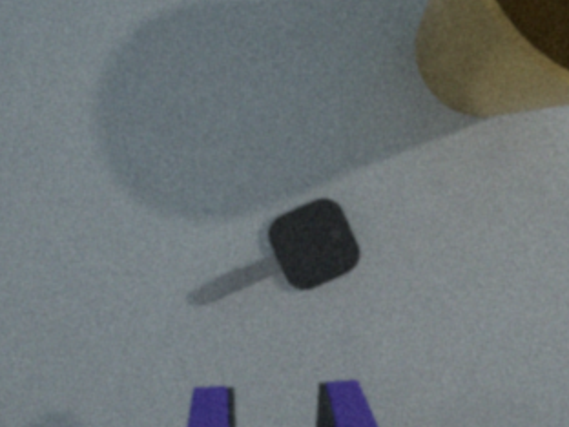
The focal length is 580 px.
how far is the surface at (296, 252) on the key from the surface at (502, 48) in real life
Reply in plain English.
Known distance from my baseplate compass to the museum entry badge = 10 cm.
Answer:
Measured in 3D, the distance from the surface at (296, 252) on the key to the surface at (502, 48) is 10.1 cm.
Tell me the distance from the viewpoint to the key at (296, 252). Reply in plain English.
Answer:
Seen from the camera, the key at (296, 252) lies at a depth of 19.9 cm.
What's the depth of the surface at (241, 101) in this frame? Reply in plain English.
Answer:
The camera is separated from the surface at (241, 101) by 20.3 cm.
